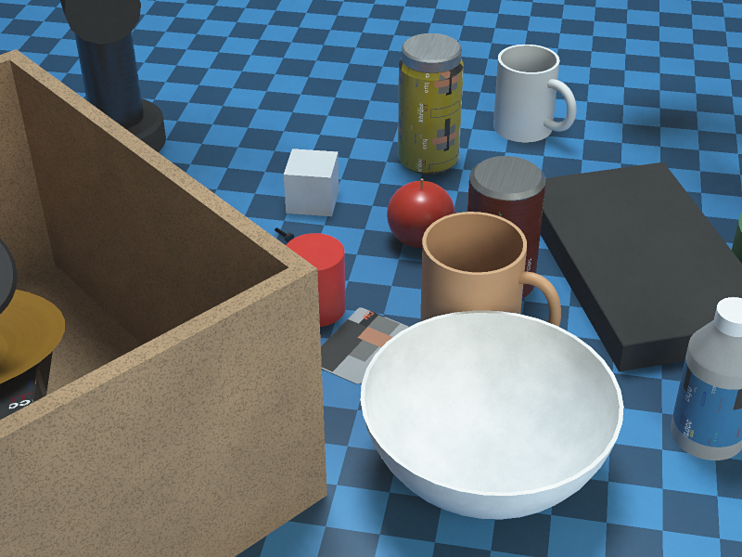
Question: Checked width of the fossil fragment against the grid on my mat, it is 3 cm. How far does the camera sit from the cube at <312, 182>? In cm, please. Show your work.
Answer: Real span: about 5.4 cm
Endpoints: (284, 180), (338, 184)
Apparent span = sqrt((338 - 284)^2 + (184 - 180)^2) = 54 px
Focal length: about 1180 px
Depth = focal length * real span / apparent span = 1180 * 5.4 / 54 = 118.0 cm
